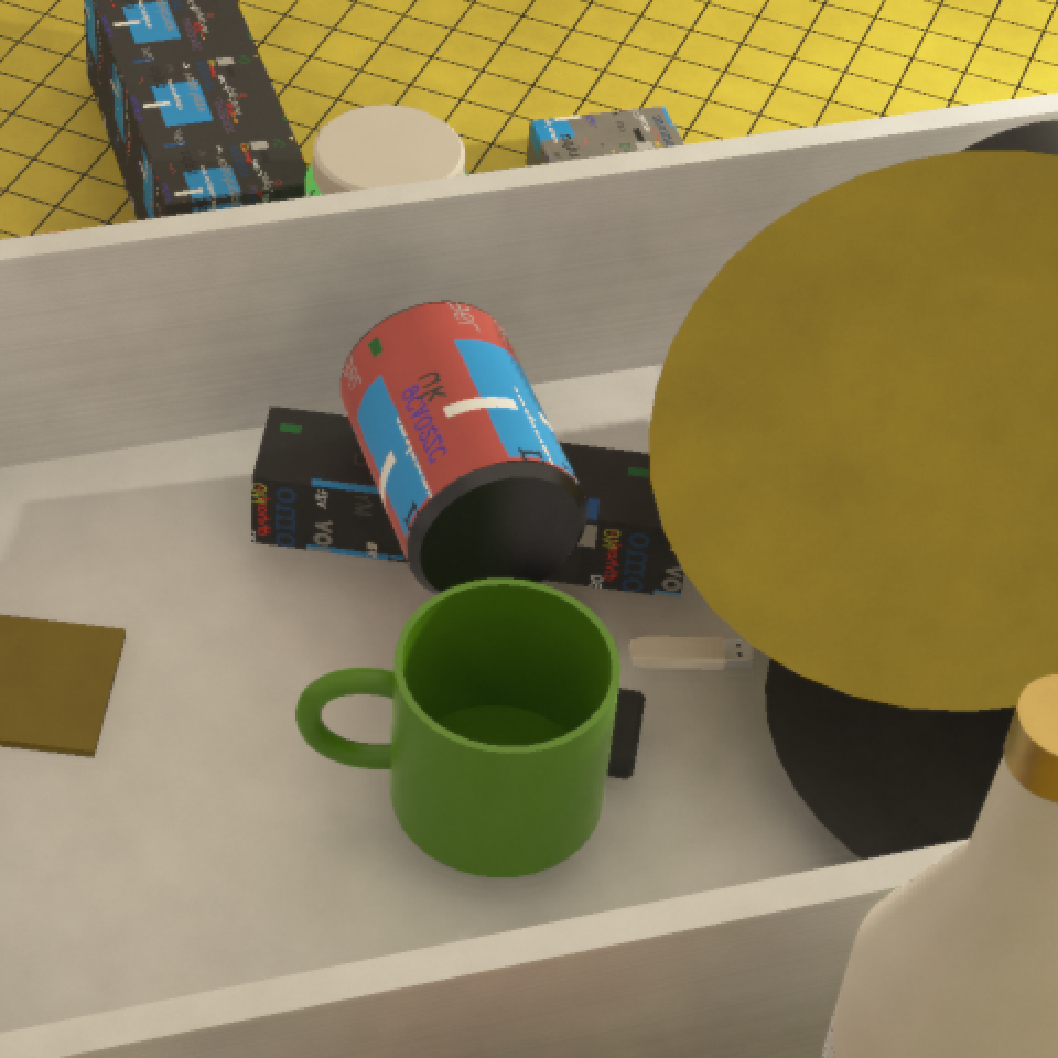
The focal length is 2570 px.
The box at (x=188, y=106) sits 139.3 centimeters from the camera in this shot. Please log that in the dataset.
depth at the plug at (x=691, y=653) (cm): 120.4
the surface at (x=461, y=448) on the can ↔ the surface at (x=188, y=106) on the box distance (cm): 36
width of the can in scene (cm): 8
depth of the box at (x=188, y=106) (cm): 139.3
